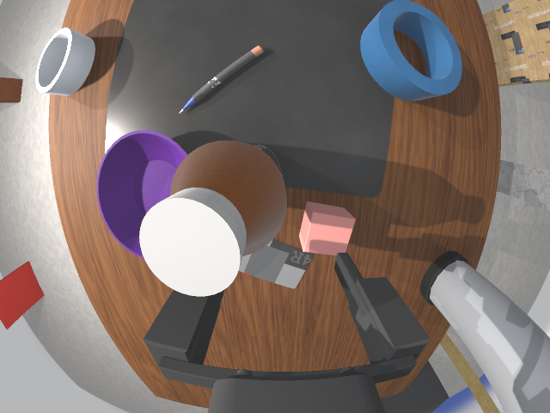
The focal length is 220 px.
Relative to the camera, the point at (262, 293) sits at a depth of 25 centimeters.
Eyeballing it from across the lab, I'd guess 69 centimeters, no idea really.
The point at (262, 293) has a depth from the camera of 25 centimeters.
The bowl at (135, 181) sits 21 centimeters from the camera.
